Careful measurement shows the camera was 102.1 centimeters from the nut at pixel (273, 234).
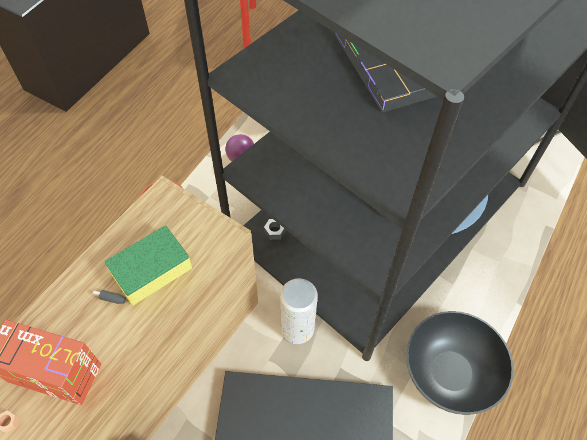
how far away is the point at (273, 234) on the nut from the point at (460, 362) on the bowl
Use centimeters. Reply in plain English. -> Measured point to point, the point at (460, 362) on the bowl and the point at (273, 234) on the nut are 36.7 centimeters apart.
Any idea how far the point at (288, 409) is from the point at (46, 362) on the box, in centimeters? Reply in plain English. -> A string stretched from the point at (46, 362) on the box to the point at (288, 409) would measure 37.4 centimeters.
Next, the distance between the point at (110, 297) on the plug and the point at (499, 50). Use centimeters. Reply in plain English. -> Measured point to point, the point at (110, 297) on the plug and the point at (499, 50) are 51.9 centimeters apart.
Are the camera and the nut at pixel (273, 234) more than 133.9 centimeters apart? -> No.
